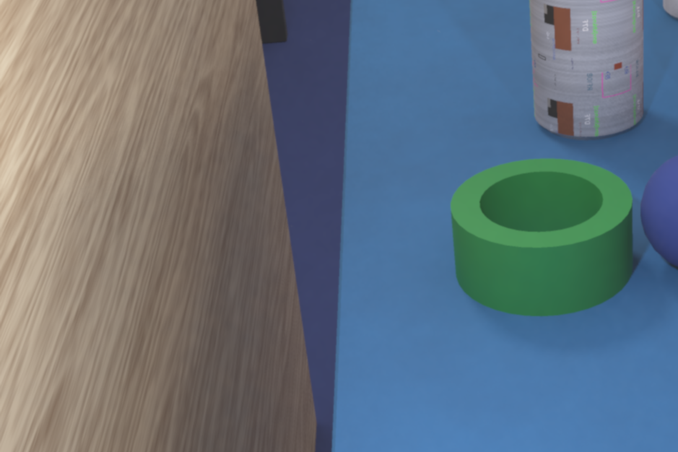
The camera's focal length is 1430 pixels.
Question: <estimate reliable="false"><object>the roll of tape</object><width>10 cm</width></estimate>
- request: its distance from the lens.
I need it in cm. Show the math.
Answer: Real span ≈ 10.8 cm
Edge pixels: (453, 238), (632, 236)
Span in the image = √((632 − 453)² + (238 − 236)²) = 179 px
Depth = focal length × real span ÷ span in the image = 1430 × 10.8 ÷ 179 = 86.3 cm
